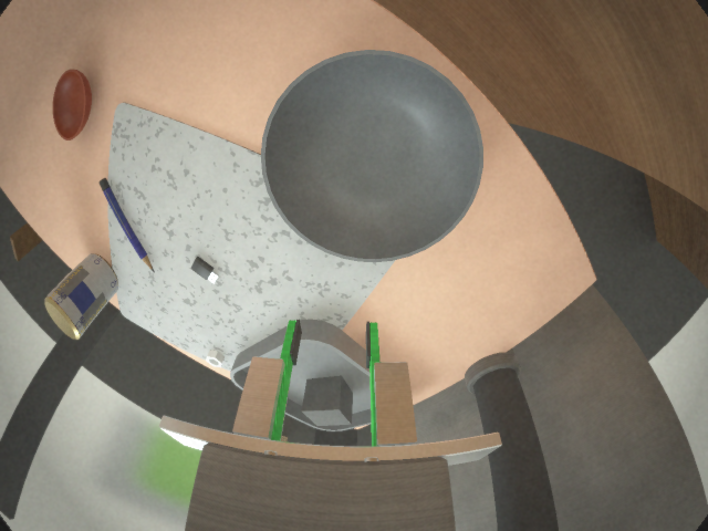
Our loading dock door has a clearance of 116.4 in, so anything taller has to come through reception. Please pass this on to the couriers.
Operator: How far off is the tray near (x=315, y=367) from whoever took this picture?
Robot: 14.1 in
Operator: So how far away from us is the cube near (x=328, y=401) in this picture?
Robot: 13.2 in
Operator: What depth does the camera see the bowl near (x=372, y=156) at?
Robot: 7.7 in
